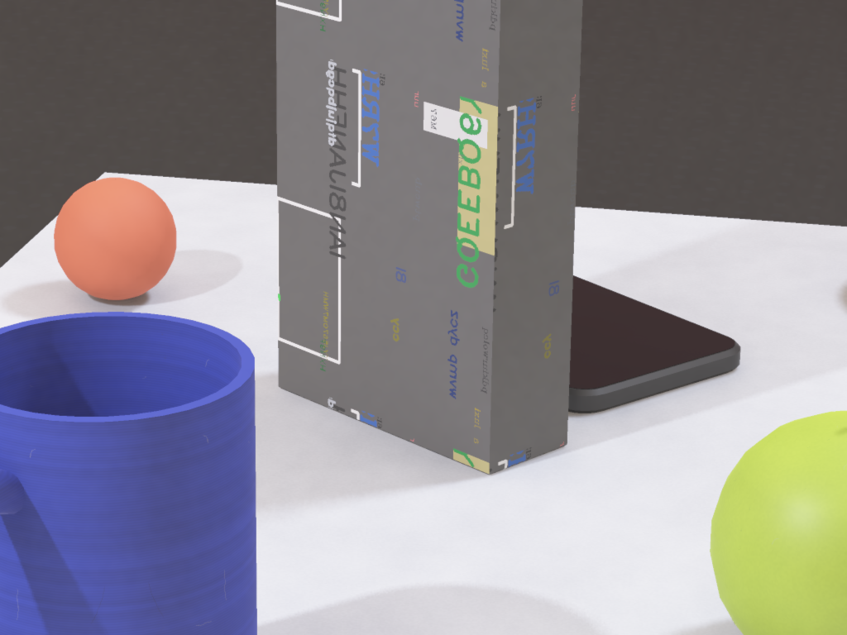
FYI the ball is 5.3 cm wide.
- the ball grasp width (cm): 5.3
